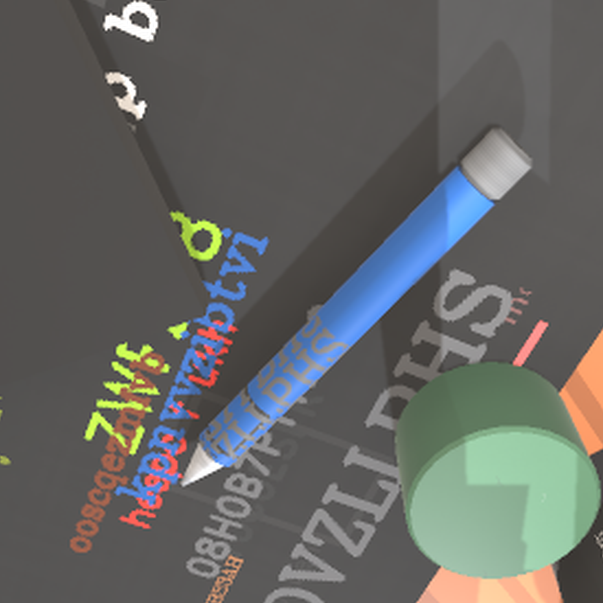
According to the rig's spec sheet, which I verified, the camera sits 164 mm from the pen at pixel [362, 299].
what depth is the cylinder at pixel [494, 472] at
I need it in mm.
162
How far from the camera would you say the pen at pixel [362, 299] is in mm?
164
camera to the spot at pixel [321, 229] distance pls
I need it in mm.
168
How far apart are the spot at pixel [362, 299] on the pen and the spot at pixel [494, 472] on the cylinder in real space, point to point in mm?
40
